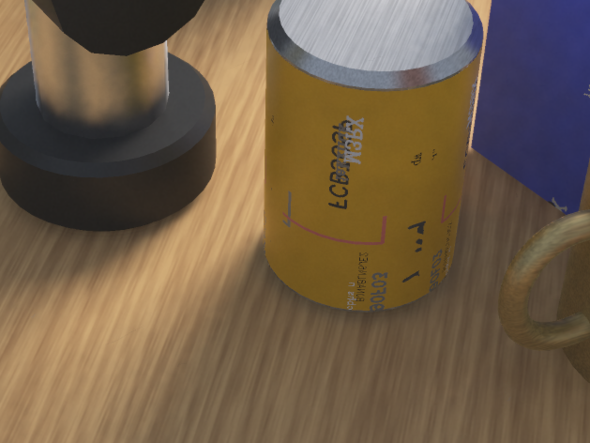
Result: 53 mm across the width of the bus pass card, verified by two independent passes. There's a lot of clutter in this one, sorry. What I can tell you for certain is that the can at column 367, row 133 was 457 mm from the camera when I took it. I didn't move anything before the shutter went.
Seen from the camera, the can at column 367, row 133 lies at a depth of 457 mm.
